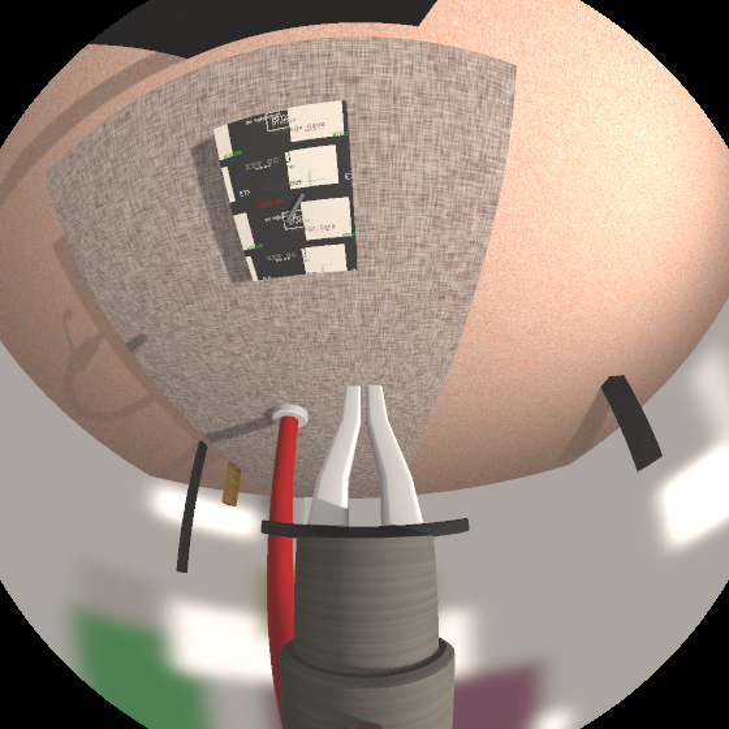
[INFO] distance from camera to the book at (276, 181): 222 millimetres
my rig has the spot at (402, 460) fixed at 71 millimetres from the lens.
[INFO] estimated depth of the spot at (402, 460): 71 millimetres
